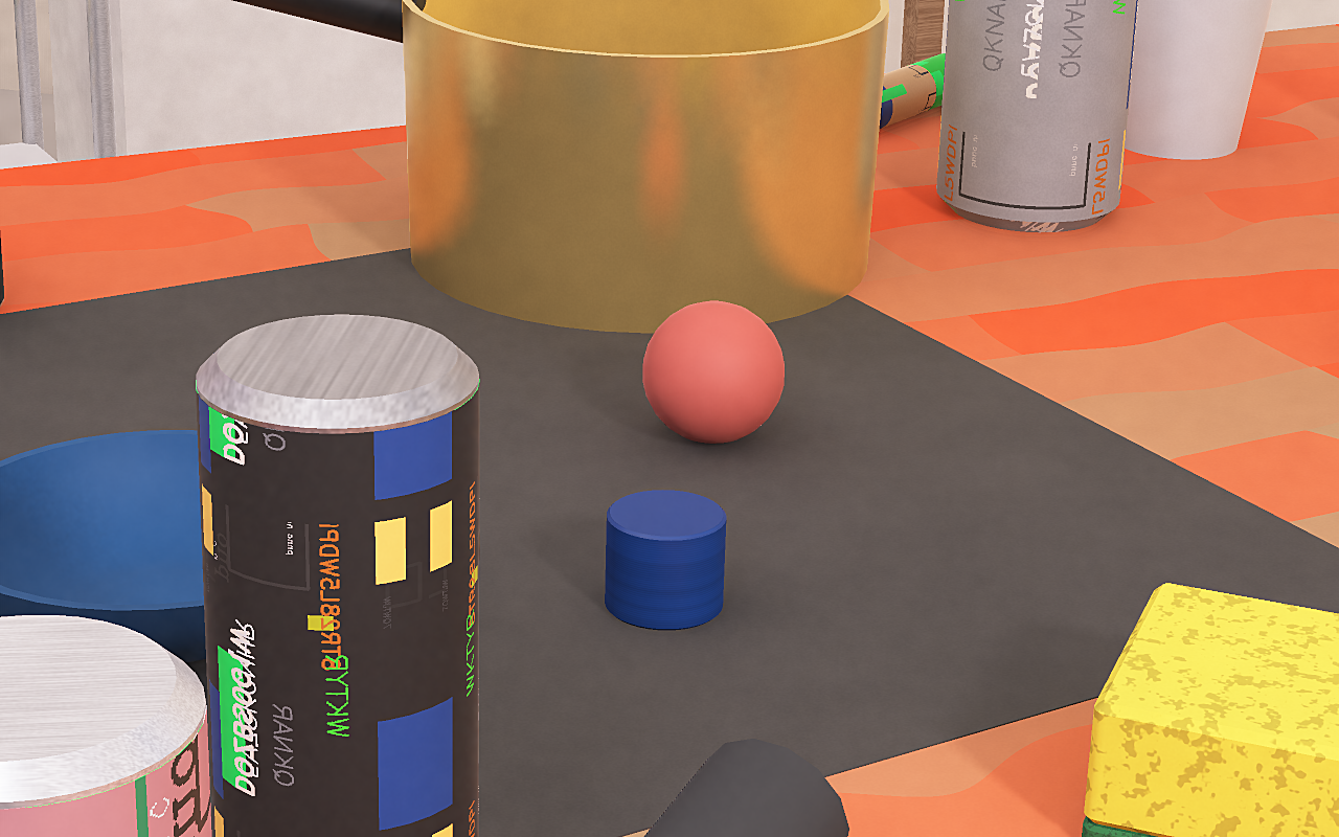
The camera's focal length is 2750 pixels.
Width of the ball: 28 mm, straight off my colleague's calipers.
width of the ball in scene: 28 mm
